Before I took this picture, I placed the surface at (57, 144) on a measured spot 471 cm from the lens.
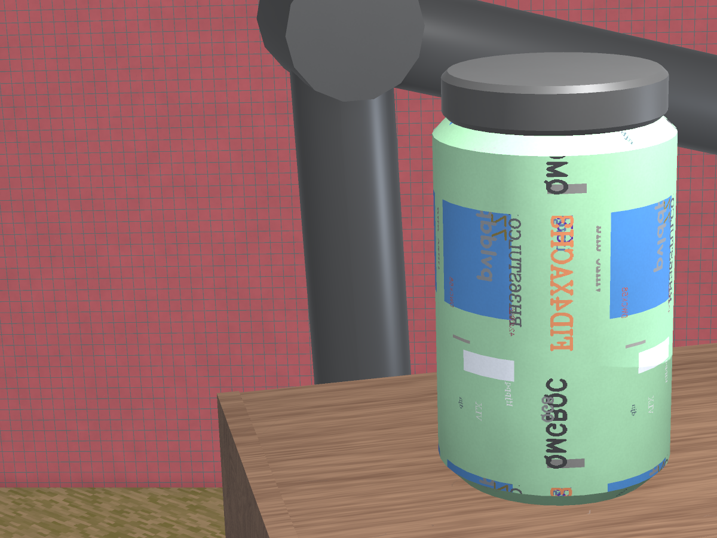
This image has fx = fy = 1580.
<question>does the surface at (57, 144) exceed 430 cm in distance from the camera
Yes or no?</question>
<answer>yes</answer>
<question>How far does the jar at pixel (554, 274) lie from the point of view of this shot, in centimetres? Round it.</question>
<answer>approximately 57 cm</answer>
